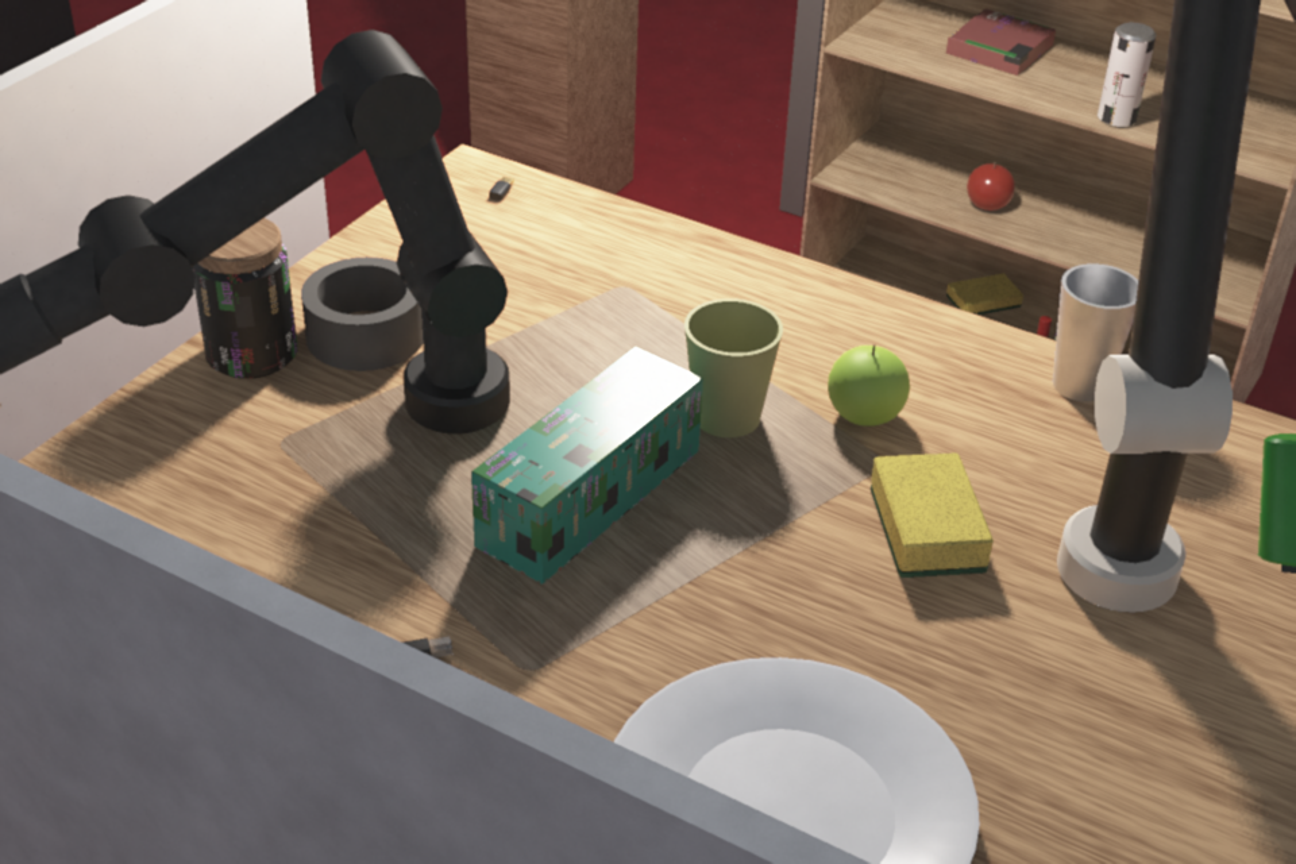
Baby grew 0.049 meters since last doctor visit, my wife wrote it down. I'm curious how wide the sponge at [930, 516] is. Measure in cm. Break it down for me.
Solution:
Depth ≈ 130.7 cm
Endpoints: (885, 530), (976, 500)
Size in pixels = √((976 − 885)² + (530 − 500)²) = 96 px
Focal length ≈ 1750 px
True size = depth × size in pixels ÷ focal length = 130.7 × 96 ÷ 1750 = 7.2 cm
